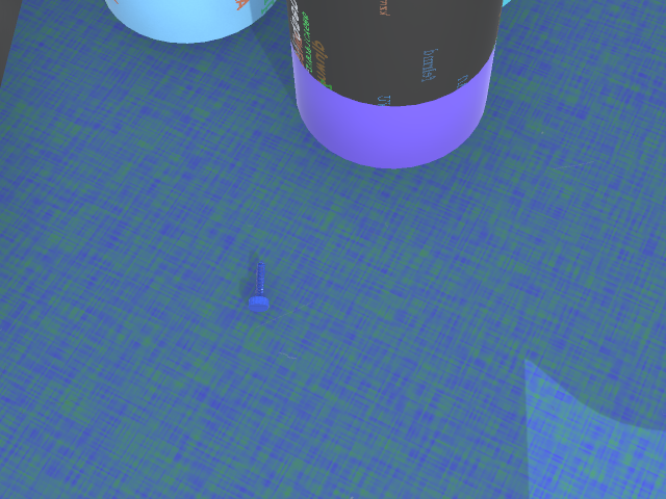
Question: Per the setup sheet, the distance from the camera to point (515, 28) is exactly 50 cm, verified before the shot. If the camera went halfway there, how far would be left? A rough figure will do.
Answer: 25 cm

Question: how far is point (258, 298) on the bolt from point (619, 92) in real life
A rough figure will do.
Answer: approx. 19 cm

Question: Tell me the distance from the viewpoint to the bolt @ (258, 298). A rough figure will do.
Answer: approx. 43 cm

